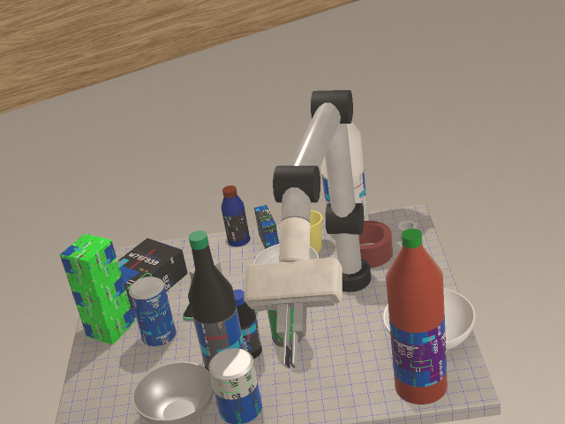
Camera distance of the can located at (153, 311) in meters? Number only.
1.6
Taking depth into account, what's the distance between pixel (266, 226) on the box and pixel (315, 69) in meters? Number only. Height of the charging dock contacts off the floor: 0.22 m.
3.09
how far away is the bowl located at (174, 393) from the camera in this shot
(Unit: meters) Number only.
1.52
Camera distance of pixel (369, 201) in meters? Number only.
3.59
